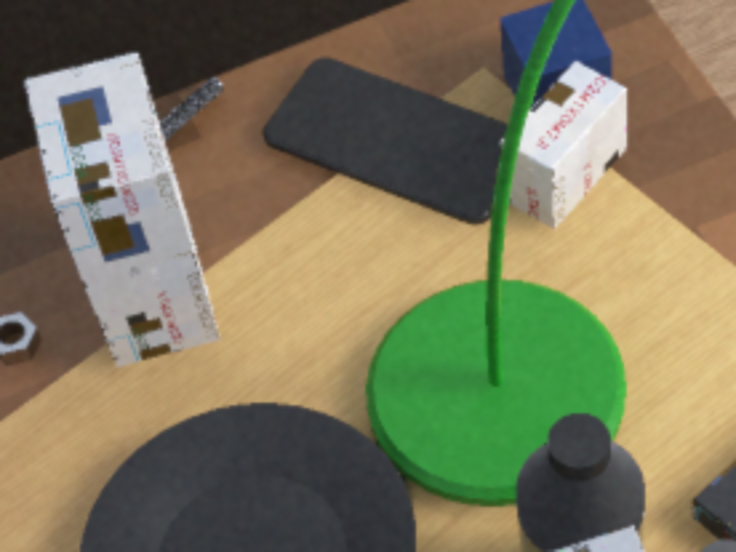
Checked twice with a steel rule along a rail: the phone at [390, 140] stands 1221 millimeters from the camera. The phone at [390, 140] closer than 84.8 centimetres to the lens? no
